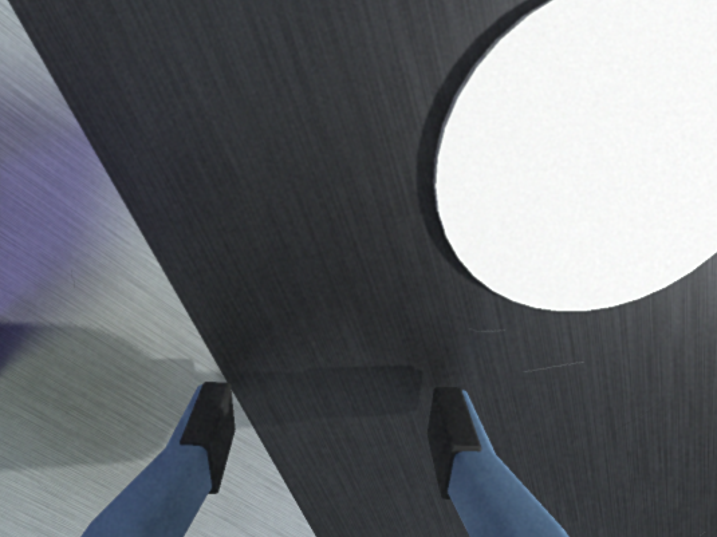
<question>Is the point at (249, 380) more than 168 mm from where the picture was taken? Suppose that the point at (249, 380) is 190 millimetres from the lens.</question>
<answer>Yes.</answer>
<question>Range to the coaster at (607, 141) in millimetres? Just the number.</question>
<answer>142</answer>
